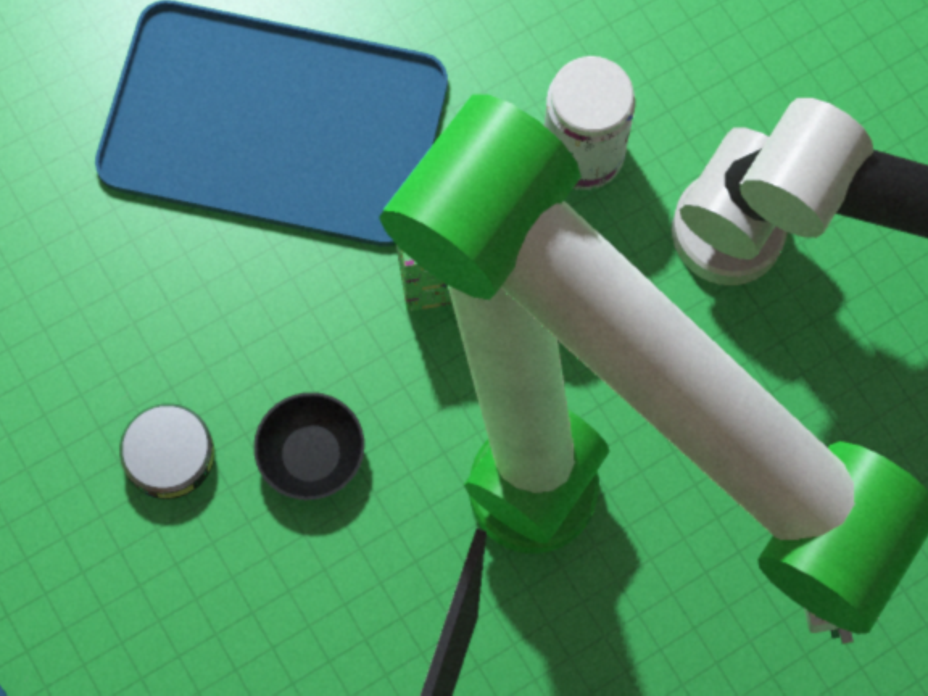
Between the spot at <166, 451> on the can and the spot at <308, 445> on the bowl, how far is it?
0.13 metres
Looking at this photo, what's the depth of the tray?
2.12 metres
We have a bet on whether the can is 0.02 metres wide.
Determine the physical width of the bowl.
0.1 metres
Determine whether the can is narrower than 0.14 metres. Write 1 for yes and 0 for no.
1
